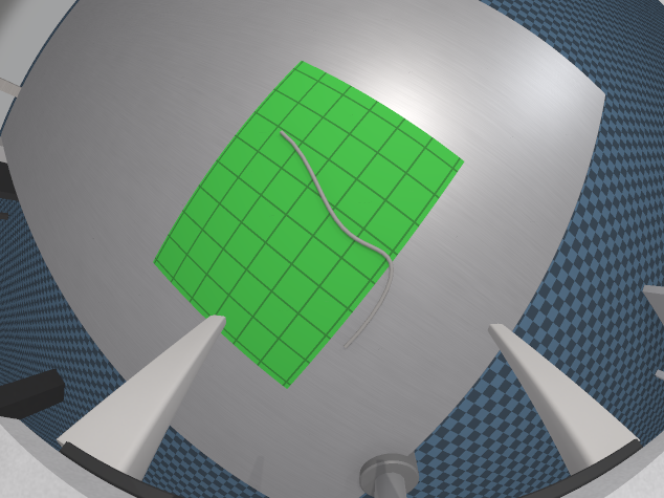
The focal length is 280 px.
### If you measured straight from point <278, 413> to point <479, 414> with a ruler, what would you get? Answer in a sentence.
They're about 93.3 cm apart.

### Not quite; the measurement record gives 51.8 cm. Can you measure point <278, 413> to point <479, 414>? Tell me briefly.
Based on your figure, 51.8 cm.

